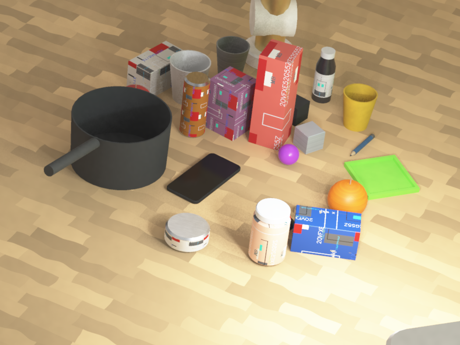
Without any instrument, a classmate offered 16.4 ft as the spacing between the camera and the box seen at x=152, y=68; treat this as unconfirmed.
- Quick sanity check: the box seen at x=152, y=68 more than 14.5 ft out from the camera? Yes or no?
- no
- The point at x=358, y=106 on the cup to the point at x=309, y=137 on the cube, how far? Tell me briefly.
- Roughly 0.5 ft.
